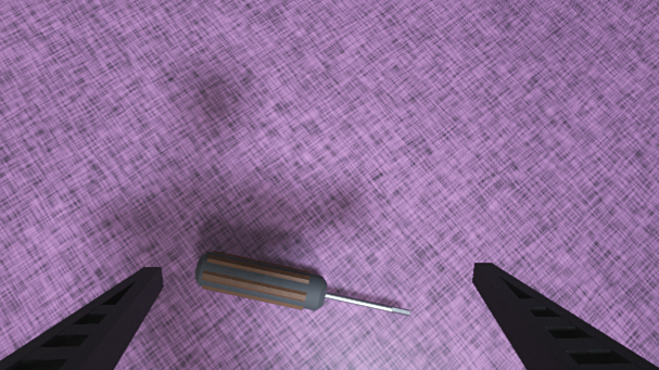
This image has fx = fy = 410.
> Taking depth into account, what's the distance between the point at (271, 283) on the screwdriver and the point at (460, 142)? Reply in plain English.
A string stretched from the point at (271, 283) on the screwdriver to the point at (460, 142) would measure 5.7 inches.
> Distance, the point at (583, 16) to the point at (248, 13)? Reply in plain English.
The segment joining the point at (583, 16) and the point at (248, 13) has a length of 9.4 inches.
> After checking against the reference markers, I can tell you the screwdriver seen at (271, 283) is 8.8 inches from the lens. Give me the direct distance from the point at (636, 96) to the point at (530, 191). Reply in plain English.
The segment joining the point at (636, 96) and the point at (530, 191) has a length of 4.6 inches.
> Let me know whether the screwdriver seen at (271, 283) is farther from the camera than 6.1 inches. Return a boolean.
True
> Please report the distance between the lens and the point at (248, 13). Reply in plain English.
The point at (248, 13) is at a depth of 11.4 inches.
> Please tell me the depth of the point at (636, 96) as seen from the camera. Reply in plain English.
The point at (636, 96) has a depth from the camera of 11.8 inches.
